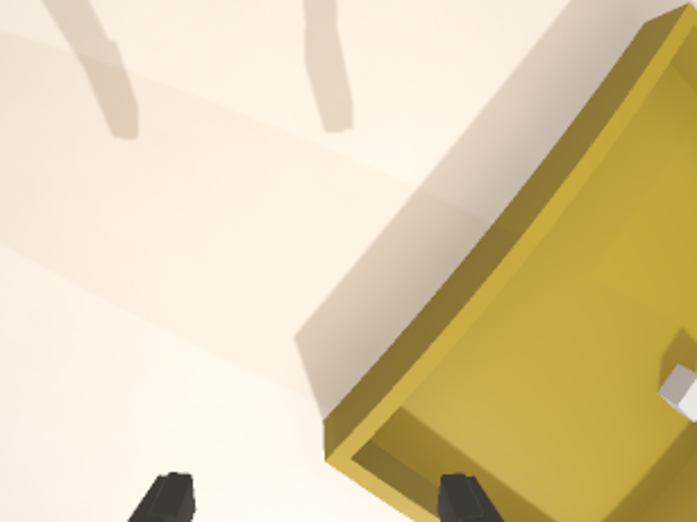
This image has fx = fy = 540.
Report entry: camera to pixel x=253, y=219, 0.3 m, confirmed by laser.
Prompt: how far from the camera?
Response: 0.3 m

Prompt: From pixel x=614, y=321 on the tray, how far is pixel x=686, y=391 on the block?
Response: 0.074 m

